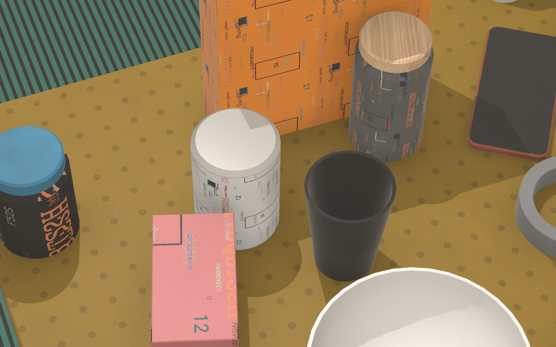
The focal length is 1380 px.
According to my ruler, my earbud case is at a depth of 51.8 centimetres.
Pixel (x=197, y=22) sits 254.7 centimetres from the camera.
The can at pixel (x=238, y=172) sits 110.8 centimetres from the camera.
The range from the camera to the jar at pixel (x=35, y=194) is 111.7 centimetres.
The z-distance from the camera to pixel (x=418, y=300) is 112.3 centimetres.
